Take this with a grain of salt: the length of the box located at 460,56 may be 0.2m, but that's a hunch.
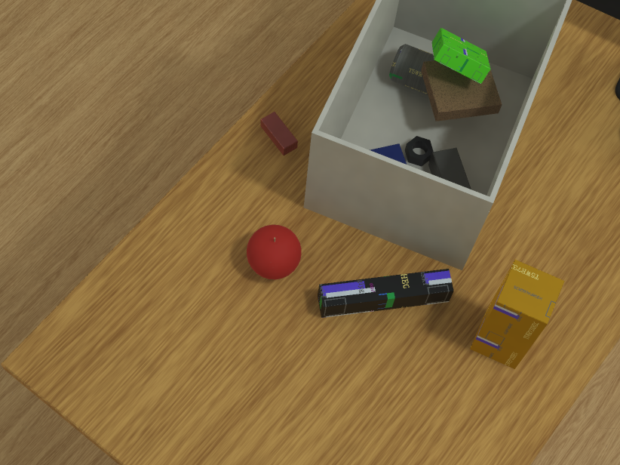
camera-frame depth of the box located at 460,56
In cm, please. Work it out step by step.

True span: about 9.8 cm
Opposite edges: (432, 41), (489, 70)
Apparent span = sqrt((489 - 432)^2 + (70 - 41)^2) = 64 px
Focal length: about 1060 px
Distance from the camera = focal length * true span / apparent span = 1060 * 9.8 / 64 = 162.3 cm
